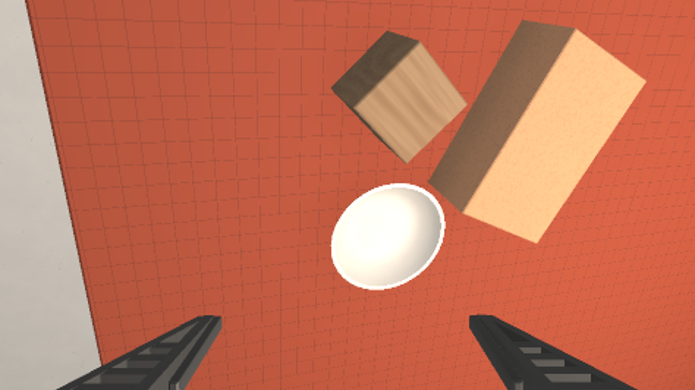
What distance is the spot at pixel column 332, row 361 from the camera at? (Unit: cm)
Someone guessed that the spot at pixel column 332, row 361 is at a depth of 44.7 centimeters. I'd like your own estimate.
Its depth is about 40.4 centimeters.

